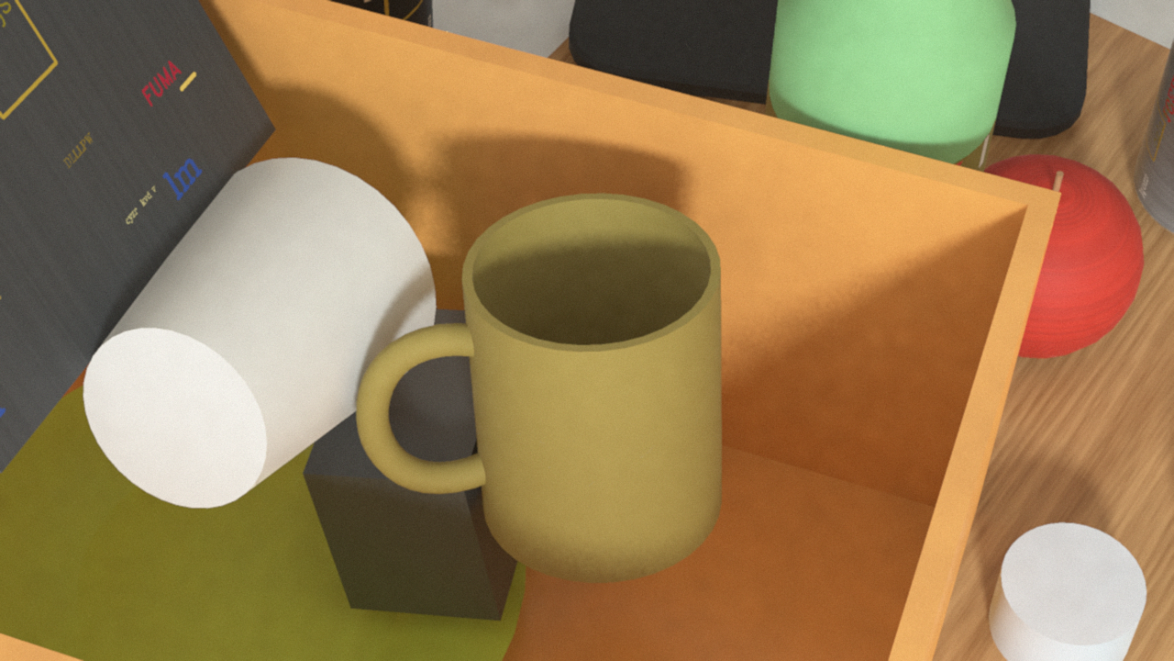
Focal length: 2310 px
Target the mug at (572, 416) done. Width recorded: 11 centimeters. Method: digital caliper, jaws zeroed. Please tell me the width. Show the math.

True size = 11.0 cm (your figure)
So the width is 11.0 cm.
